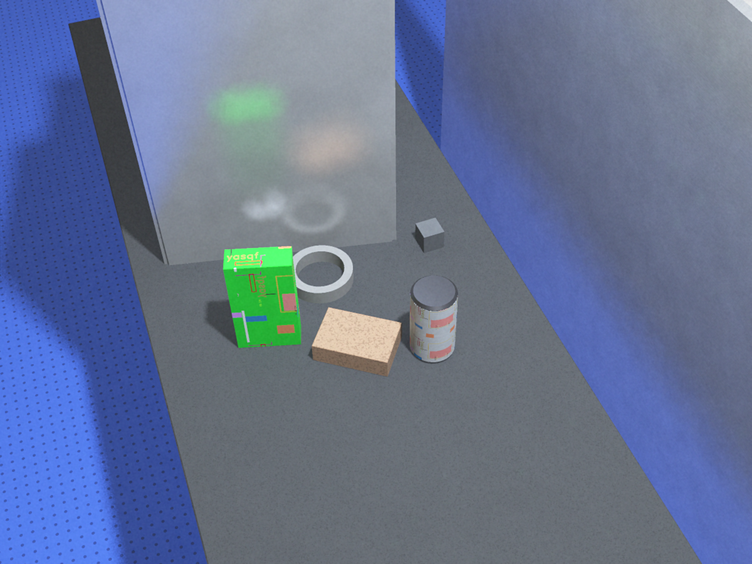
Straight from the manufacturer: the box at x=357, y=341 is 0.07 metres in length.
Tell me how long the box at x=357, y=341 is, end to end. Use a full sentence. The longest visible dimension of the box at x=357, y=341 is 0.07 metres.
